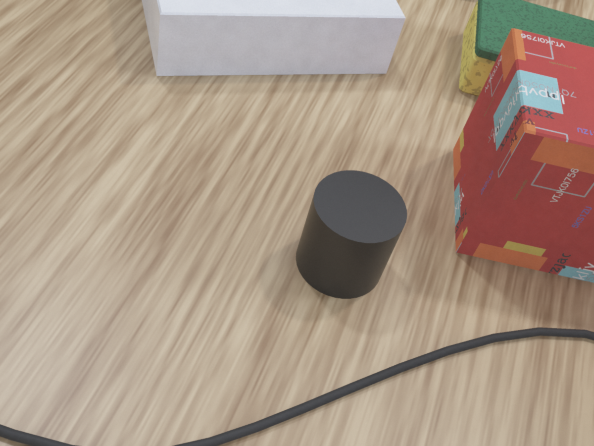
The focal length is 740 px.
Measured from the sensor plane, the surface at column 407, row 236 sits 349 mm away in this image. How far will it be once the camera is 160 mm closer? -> 189 mm
